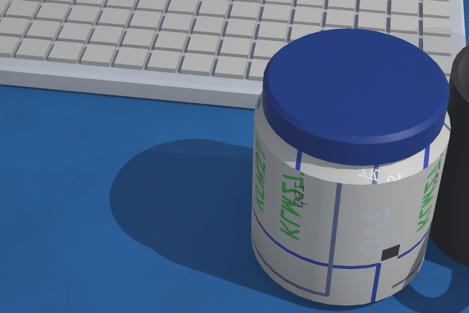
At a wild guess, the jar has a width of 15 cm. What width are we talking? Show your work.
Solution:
Depth ≈ 38.8 cm
Opposite edges: (253, 146), (439, 186)
Size in the image = √((439 − 253)² + (186 − 146)²) = 190 px
Focal length ≈ 930 px
Real size = depth × size in the image ÷ focal length = 38.8 × 190 ÷ 930 = 7.9 cm
